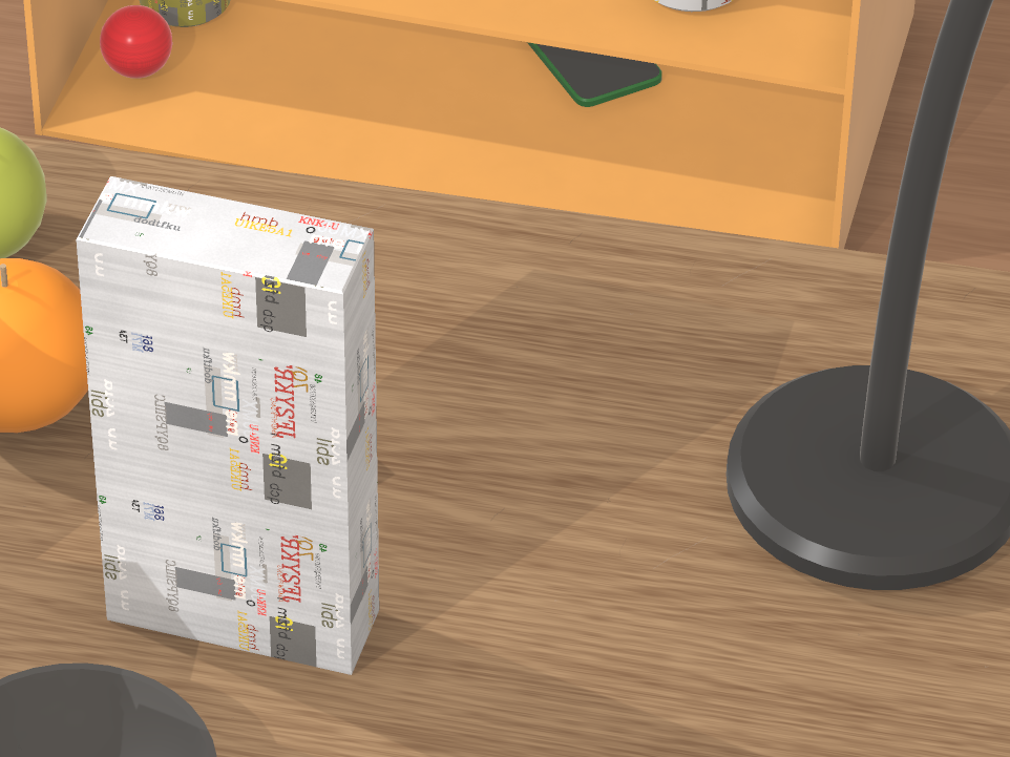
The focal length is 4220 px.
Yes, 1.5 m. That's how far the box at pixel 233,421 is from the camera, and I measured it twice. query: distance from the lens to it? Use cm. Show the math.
Distance from the camera = 150.0 cm (given)
Answer: 150.0 cm
